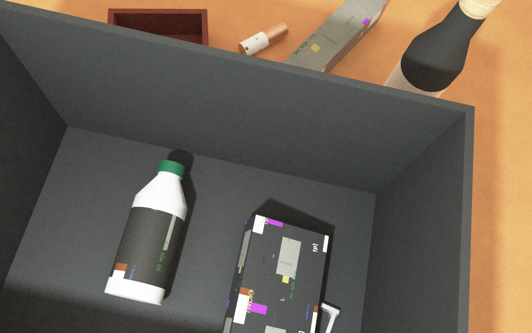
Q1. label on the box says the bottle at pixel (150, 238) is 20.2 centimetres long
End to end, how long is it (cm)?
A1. 20.2 centimeters end to end.

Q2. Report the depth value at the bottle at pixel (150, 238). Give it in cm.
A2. Depth: 60.4 centimeters.

